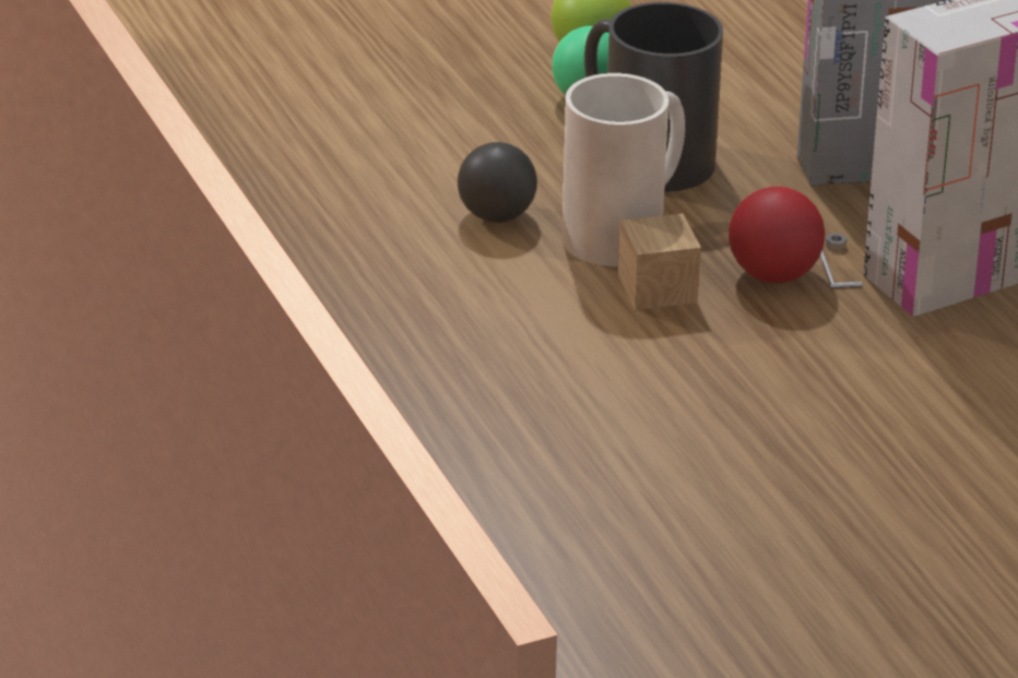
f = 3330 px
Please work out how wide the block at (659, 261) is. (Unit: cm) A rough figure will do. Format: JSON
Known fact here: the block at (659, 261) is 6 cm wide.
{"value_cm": 6}
